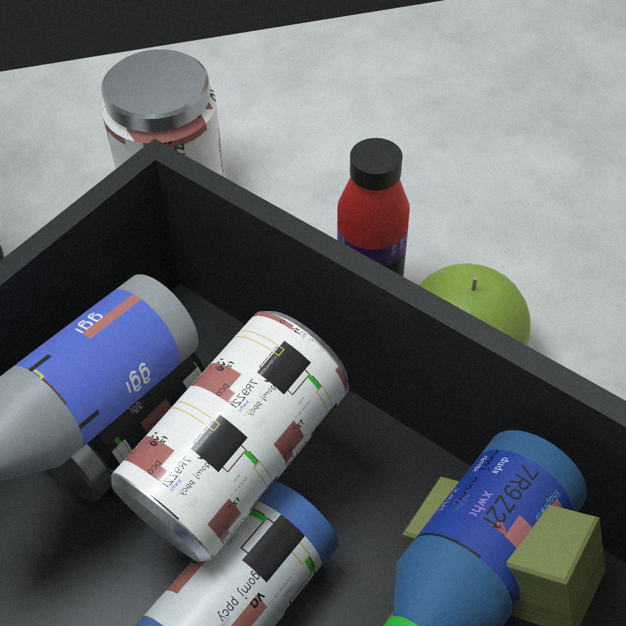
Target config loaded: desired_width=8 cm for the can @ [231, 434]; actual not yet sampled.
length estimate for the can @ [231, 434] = 13 cm.
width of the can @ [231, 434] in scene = 6 cm.
